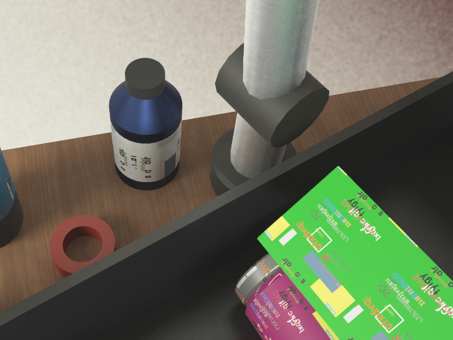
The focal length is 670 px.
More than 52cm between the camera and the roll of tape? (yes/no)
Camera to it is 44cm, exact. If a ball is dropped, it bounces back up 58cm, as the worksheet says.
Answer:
No
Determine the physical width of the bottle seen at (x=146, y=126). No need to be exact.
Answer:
4cm
